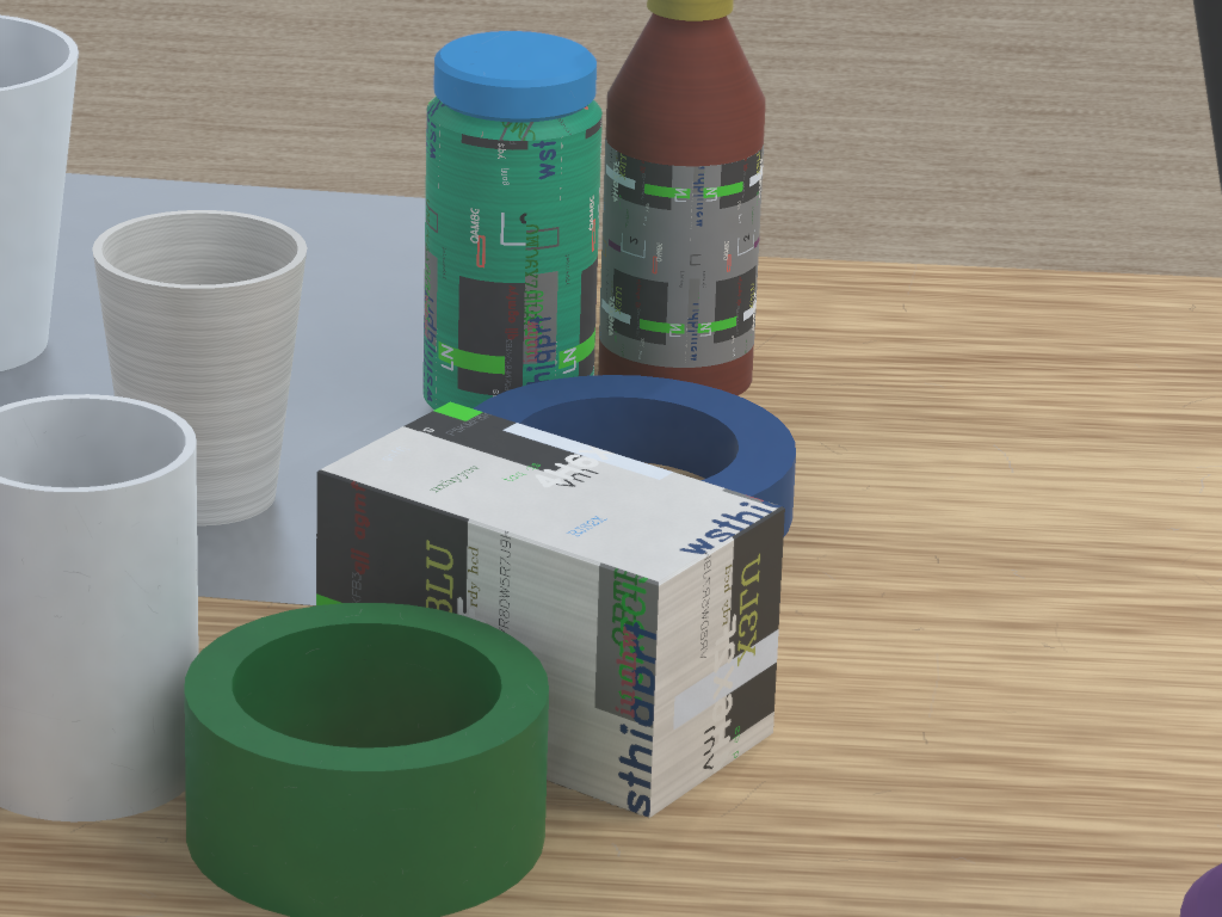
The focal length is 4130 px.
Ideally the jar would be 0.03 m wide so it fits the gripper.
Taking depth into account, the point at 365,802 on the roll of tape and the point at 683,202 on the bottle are 0.37 m apart.
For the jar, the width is 0.06 m.
